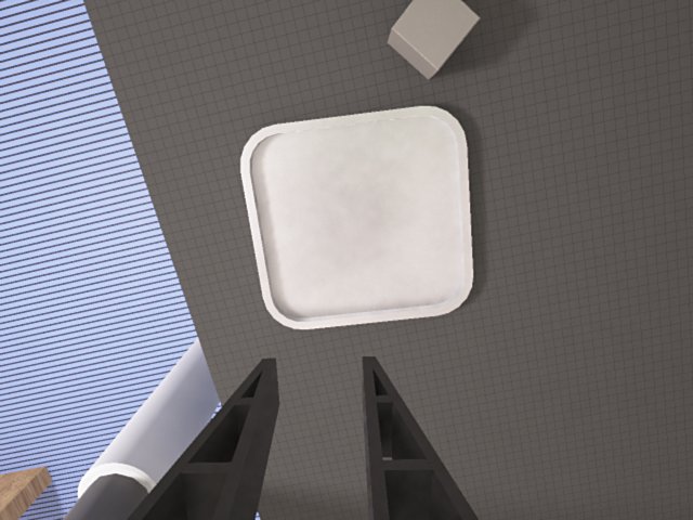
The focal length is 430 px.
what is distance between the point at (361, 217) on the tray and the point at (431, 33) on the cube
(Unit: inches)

6.2

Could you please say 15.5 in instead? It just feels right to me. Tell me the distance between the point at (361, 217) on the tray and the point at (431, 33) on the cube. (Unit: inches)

6.2

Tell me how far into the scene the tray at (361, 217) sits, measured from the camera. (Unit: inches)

15.6

